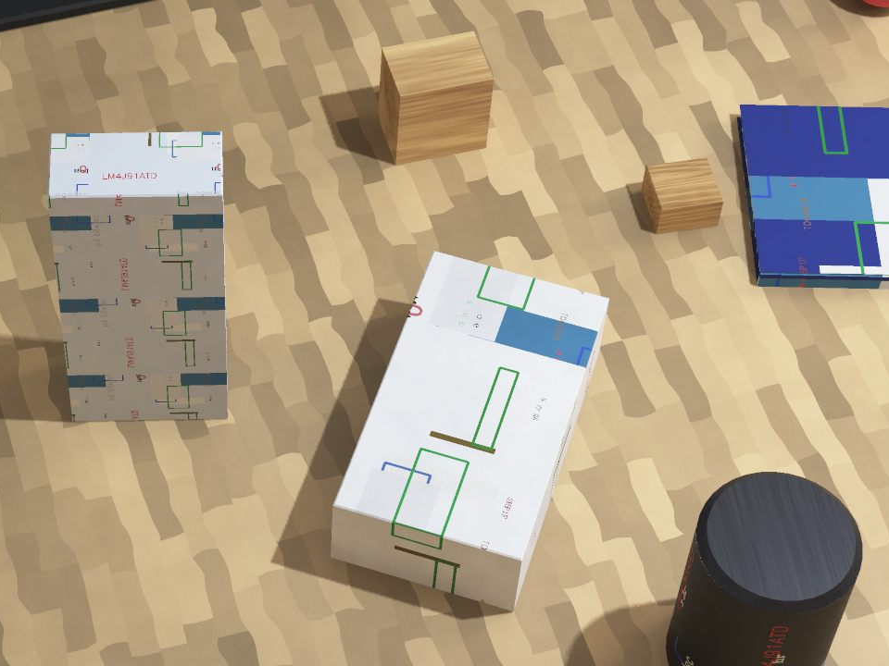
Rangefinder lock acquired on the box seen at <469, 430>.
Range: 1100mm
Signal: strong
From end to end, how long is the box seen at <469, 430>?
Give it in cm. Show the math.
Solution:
Distance from the camera ≈ 110.0 cm (from the question)
Edge pixels: (415, 582), (517, 273)
Size in pixels = √((517 - 415)² + (582 - 273)²) = 325 px
Focal length ≈ 2410 px
True size = distance from the camera × size in pixels / focal length = 110.0 × 325 / 2410 = 14.8 cm
